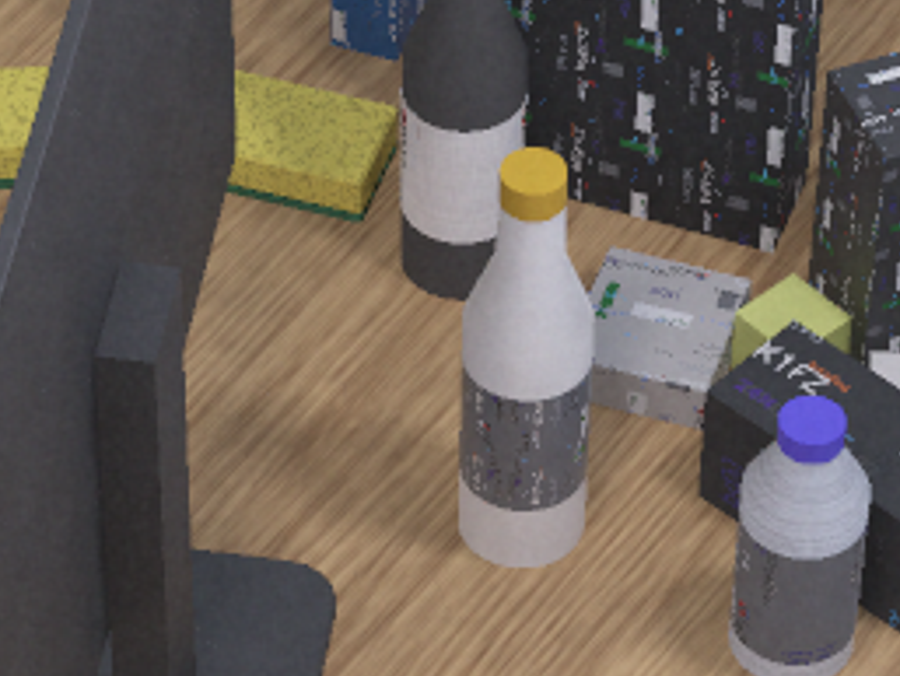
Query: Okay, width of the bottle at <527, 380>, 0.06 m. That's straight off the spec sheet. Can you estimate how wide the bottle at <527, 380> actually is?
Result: 0.06 m
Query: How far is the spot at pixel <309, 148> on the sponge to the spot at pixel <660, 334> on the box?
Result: roughly 0.22 m
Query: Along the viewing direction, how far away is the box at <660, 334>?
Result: roughly 2.5 m
